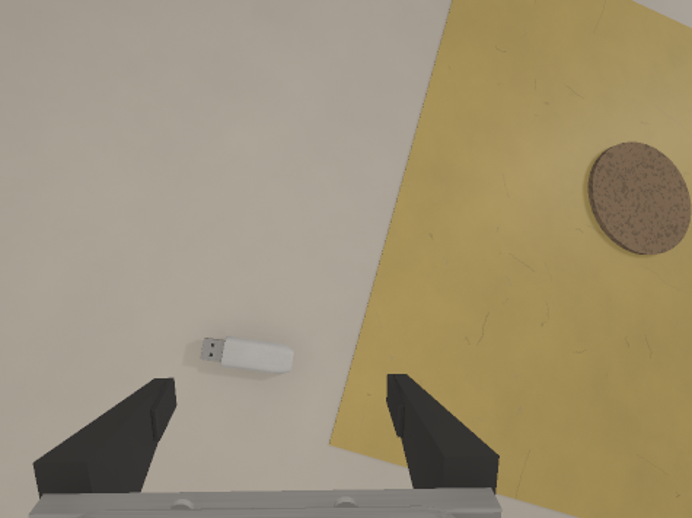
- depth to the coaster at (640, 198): 329 millimeters
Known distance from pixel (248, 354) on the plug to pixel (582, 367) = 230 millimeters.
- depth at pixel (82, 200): 222 millimeters
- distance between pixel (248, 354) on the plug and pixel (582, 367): 230 millimeters
